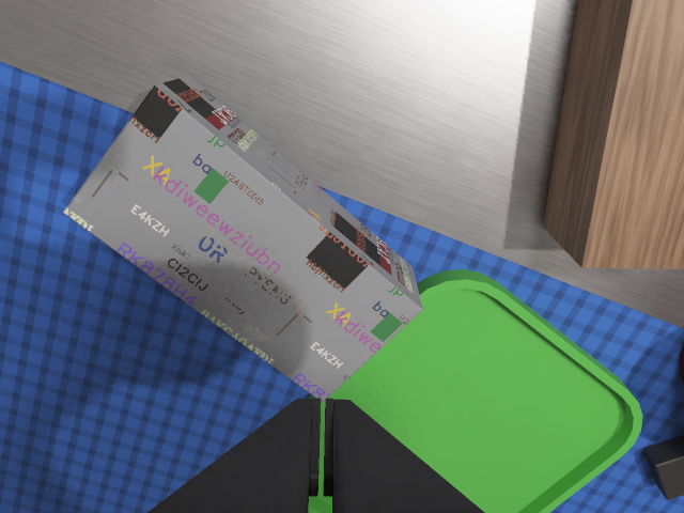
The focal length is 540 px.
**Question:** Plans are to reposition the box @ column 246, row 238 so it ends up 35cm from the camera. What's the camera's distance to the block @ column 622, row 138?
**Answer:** roughly 19.8cm

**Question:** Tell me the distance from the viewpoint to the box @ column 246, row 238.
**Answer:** roughly 21.8cm

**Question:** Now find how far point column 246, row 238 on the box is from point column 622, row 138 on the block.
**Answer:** roughly 14.7cm

